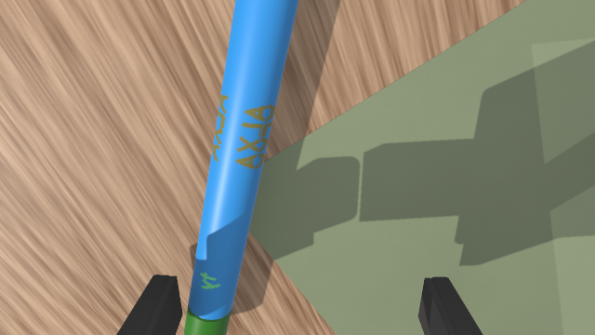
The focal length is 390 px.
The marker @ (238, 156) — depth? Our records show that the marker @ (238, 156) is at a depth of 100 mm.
100 mm
